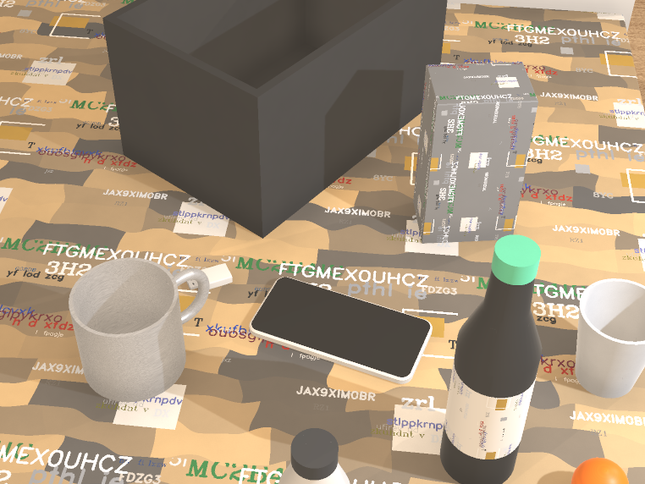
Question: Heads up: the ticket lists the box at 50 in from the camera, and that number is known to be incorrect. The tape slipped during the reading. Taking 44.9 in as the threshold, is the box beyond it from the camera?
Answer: No.

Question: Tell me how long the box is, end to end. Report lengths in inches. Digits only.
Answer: 7

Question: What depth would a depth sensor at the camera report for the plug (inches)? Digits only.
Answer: 37.2

